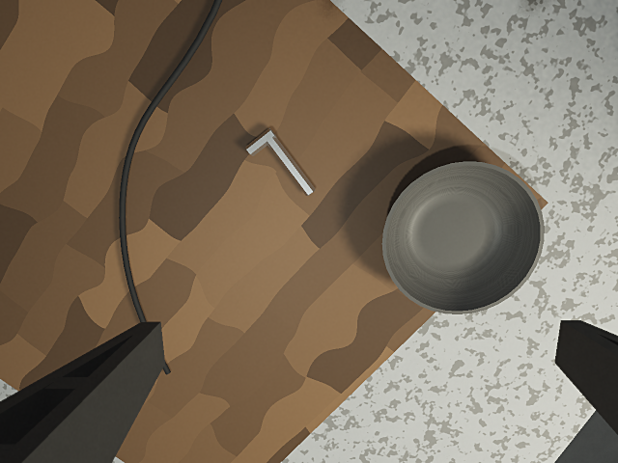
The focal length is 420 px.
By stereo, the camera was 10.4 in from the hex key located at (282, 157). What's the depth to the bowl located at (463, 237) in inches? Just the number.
10.9
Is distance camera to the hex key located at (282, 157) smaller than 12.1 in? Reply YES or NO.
YES.
